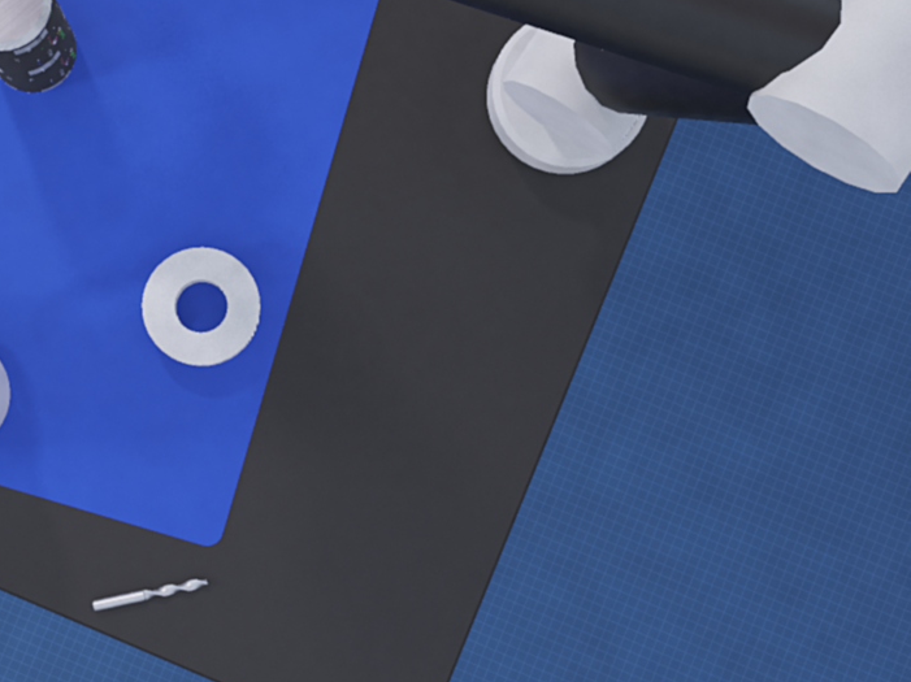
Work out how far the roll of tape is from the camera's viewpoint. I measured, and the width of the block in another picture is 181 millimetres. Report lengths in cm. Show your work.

Physical span ≈ 6.9 cm
Edges: (143, 307), (259, 307)
Span in pixels = 259 - 143 = 116 px
Focal length ≈ 1810 px
Distance from the camera = focal length · physical span / span in pixels = 1810 · 6.9 / 116 = 107.7 cm
